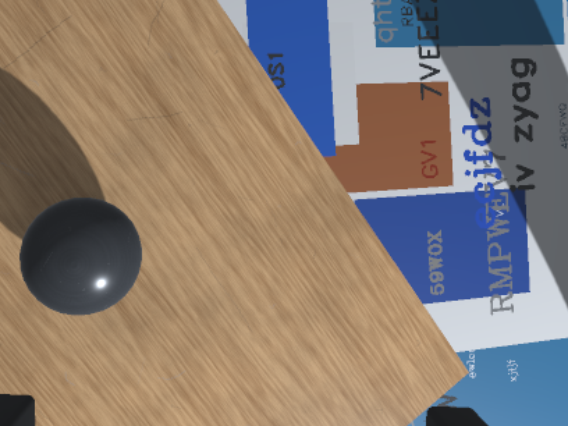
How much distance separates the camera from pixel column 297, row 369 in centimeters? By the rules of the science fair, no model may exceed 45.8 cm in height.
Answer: 29.9 cm
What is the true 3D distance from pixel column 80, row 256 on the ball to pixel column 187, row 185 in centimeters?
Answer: 8.6 cm
